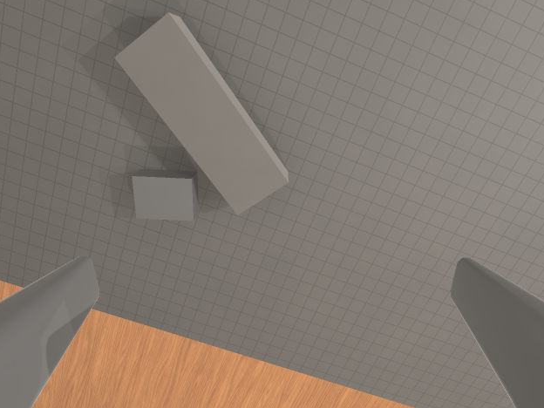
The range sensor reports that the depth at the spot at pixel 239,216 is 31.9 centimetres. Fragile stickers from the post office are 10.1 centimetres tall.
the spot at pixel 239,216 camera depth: 31.9 centimetres
